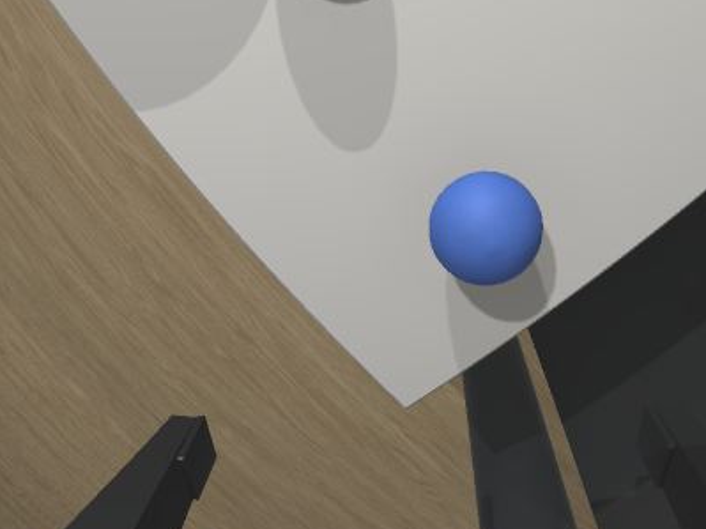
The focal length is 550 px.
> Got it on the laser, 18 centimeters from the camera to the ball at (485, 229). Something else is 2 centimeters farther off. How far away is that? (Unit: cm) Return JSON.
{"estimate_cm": 20}
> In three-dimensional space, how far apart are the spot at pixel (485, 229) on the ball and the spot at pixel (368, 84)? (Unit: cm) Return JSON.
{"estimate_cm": 7.6}
